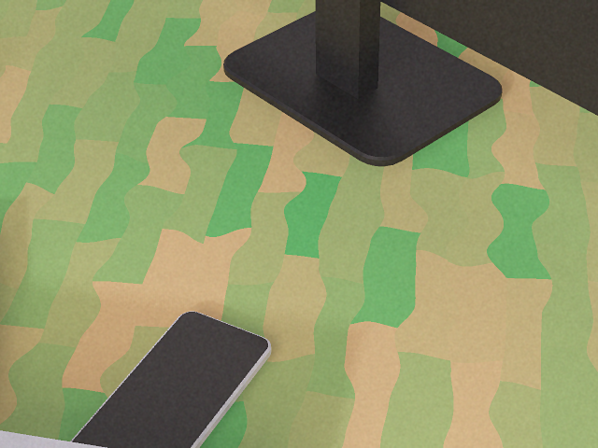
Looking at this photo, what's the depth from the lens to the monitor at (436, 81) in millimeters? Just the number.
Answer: 1172
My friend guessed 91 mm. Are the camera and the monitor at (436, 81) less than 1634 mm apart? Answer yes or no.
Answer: yes
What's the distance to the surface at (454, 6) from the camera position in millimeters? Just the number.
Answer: 1043
